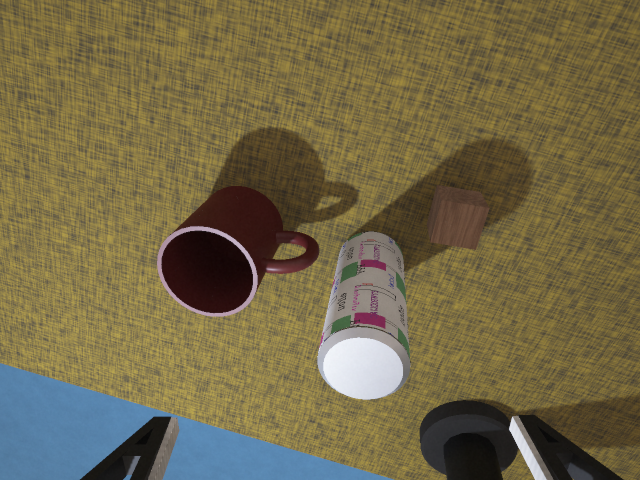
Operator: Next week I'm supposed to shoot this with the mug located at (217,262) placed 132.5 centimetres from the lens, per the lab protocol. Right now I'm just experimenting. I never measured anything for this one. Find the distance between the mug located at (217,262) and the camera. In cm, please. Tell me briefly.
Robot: About 36.7 centimetres.
